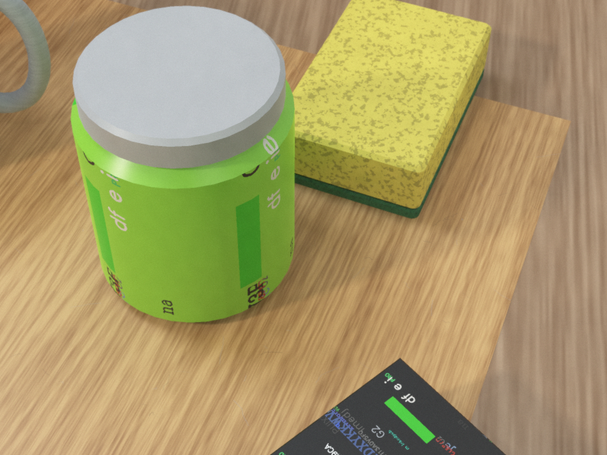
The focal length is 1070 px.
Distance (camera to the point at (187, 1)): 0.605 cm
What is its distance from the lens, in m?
I think there's been a mix-up: it looks like 0.605 m, not 0.605 cm.

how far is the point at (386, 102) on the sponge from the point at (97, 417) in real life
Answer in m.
0.196 m

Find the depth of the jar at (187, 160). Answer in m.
0.382 m

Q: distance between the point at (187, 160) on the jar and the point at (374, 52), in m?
0.172 m

